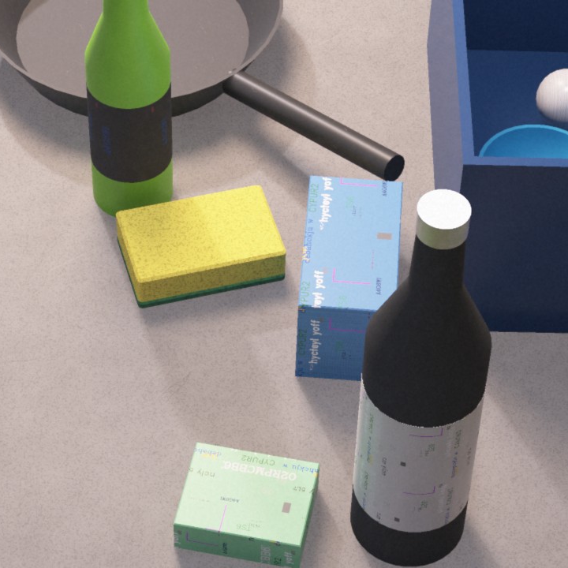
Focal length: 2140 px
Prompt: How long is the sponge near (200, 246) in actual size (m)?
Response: 0.11

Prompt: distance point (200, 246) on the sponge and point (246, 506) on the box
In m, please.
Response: 0.23

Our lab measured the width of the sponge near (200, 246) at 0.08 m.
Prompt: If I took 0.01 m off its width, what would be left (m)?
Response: 0.07

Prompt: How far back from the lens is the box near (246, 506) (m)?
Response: 1.47

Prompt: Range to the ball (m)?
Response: 1.72

